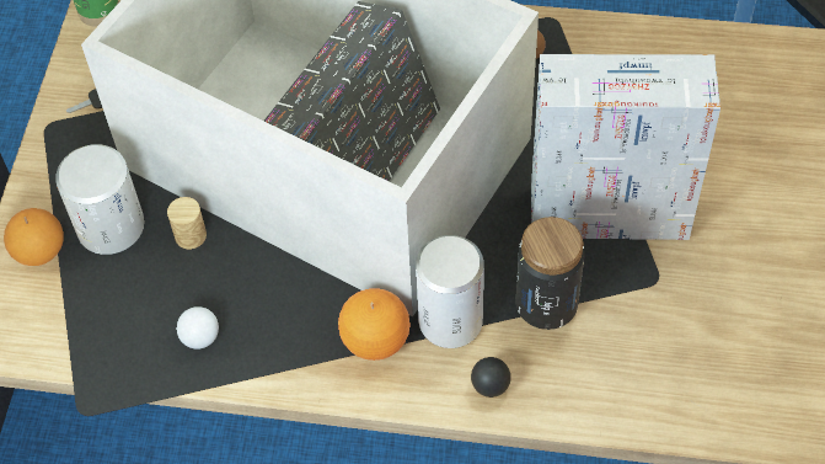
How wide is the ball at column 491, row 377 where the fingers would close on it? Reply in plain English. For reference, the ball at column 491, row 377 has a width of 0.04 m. In reality, the ball at column 491, row 377 is 0.04 m wide.
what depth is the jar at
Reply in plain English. The scene depth at the jar is 1.46 m.
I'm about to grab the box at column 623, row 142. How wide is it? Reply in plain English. Edge to edge, the box at column 623, row 142 spans 0.18 m.
